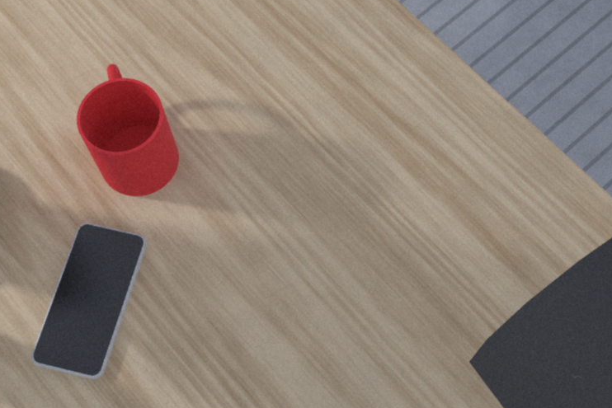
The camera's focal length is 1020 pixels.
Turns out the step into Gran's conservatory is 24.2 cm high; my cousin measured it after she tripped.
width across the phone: 7 cm.
